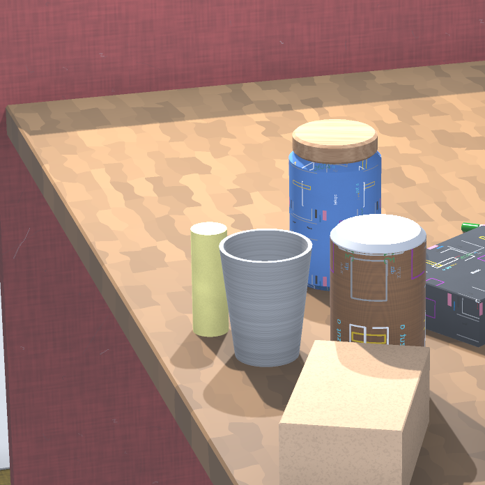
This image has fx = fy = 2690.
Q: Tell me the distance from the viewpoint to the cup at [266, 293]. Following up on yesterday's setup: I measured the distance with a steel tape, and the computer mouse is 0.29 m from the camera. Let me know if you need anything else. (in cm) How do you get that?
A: Real size ≈ 10.1 cm
Opposite edges: (265, 228), (265, 366)
Apparent size = 366 - 228 = 138 px
Depth = focal length * real size / apparent size = 2690 * 10.1 / 138 = 196.9 cm
